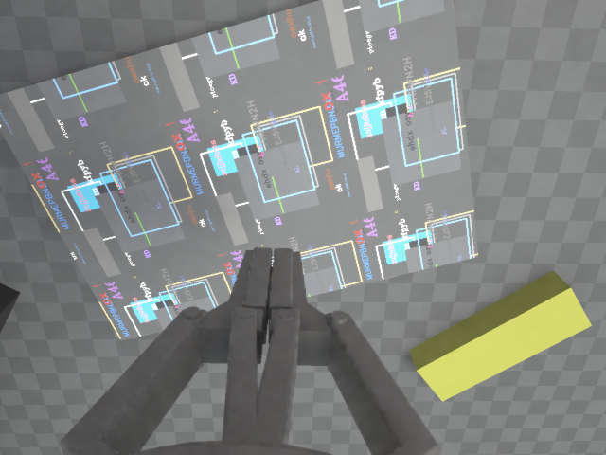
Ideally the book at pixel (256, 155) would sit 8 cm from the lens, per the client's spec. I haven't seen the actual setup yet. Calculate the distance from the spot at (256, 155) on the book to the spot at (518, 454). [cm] 35 cm
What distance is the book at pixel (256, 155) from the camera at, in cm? 25 cm
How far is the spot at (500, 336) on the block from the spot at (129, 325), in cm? 25 cm
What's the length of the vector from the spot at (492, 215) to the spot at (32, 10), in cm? 29 cm
